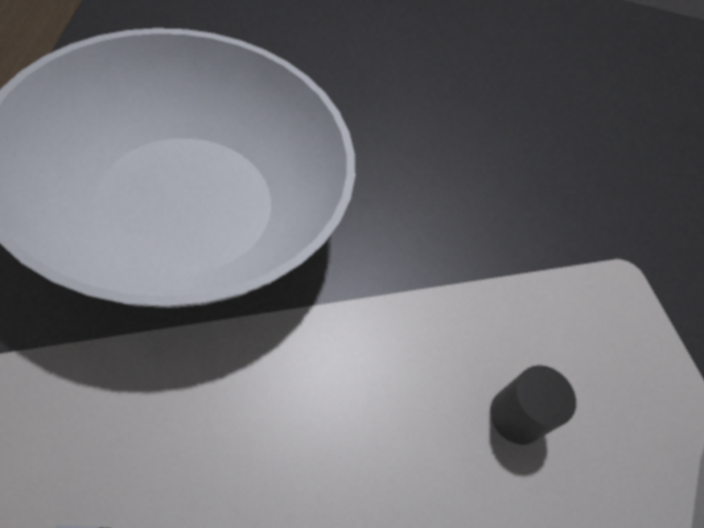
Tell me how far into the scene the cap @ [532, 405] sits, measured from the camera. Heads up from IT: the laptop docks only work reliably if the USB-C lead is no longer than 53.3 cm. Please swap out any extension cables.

17.2 cm

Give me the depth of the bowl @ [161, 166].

22.2 cm

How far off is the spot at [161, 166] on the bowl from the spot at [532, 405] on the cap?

16.4 cm

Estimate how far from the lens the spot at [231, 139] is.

23.3 cm

